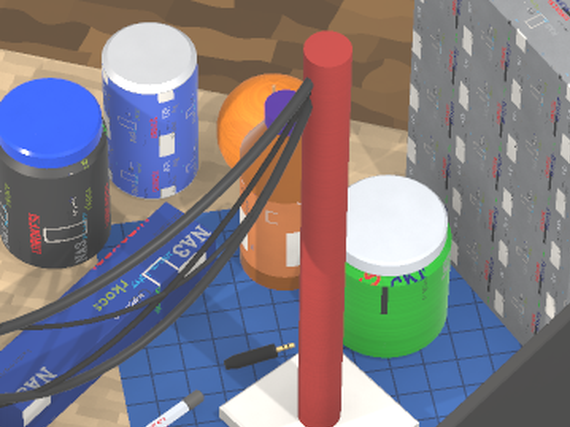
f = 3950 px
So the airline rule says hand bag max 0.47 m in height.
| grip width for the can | 0.07 m |
